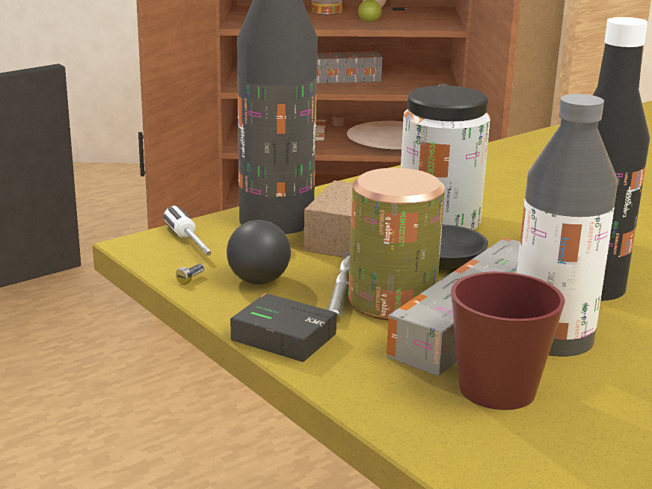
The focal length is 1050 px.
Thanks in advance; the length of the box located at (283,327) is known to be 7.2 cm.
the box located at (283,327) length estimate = 7.2 cm
